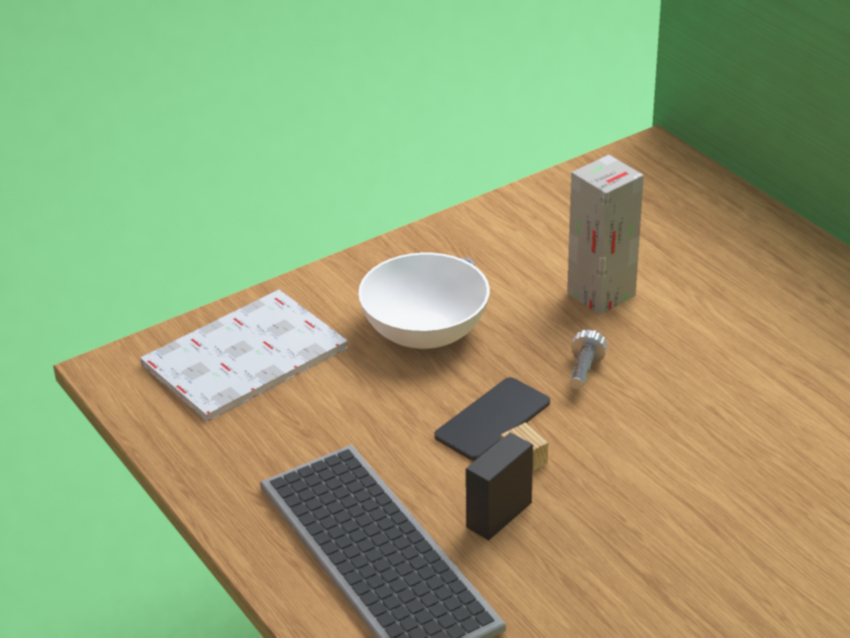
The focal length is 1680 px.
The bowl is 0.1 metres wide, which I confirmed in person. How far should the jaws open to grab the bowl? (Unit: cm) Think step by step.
Physical size = 10.0 cm (given)
So the width is 10.0 cm.
